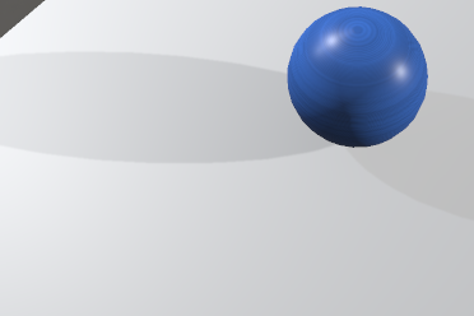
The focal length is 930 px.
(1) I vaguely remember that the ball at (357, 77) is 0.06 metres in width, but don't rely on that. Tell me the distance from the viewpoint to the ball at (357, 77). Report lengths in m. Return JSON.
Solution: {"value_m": 0.25}
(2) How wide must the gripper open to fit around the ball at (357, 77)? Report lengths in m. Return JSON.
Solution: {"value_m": 0.04}
